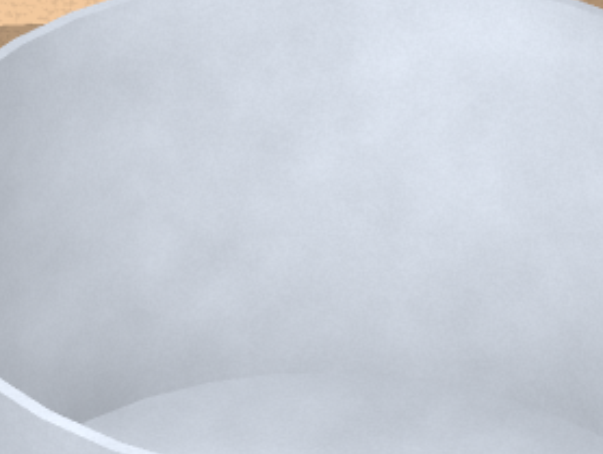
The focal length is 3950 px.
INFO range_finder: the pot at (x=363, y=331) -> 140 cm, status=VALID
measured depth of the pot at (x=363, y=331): 140 cm
